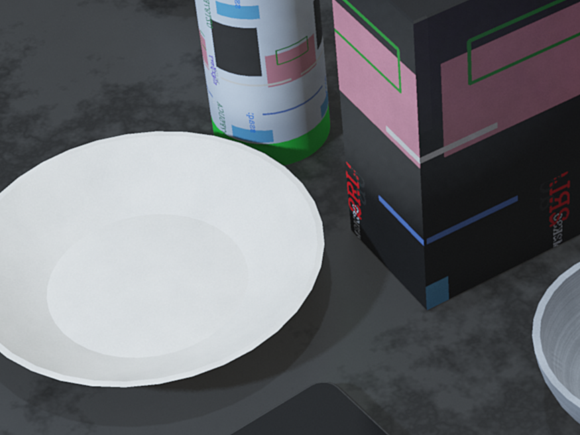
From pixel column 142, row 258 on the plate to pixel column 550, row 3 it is 23.1 cm.
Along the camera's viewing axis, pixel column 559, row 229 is 91.4 cm out.
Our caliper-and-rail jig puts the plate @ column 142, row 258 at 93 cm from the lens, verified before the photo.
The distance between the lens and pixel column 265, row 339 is 89.2 cm.
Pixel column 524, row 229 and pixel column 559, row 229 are 2.2 cm apart.
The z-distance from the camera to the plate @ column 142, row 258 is 93 cm.
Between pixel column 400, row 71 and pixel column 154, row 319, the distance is 17 cm.
